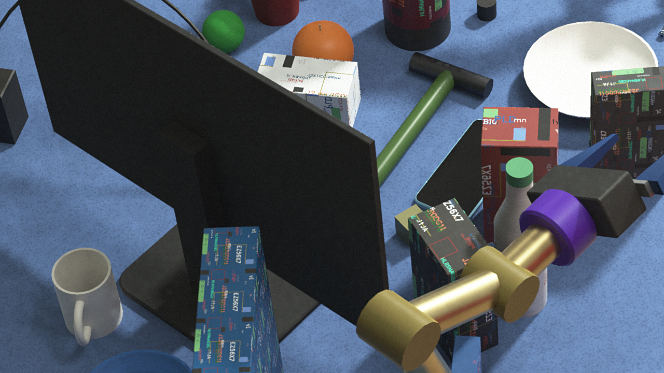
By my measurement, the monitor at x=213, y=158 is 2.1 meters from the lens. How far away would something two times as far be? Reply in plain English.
That comes to 4.2 meters.
